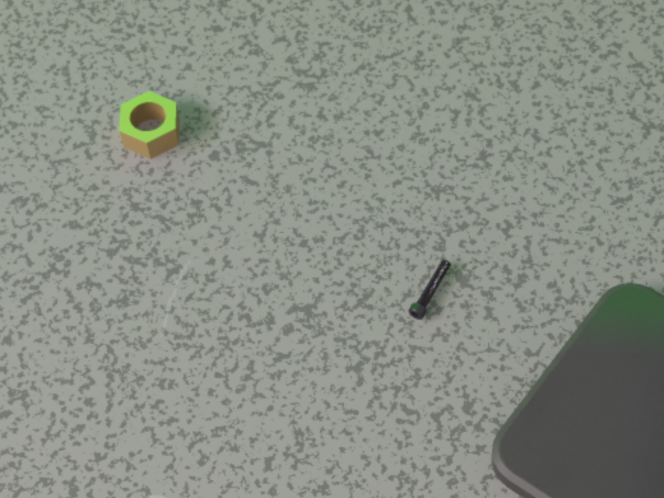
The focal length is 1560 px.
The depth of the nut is 45.6 cm.
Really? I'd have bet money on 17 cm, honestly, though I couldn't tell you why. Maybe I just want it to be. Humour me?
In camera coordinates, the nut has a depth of 45.6 cm.
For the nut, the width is 1.7 cm.
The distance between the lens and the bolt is 42.4 cm.
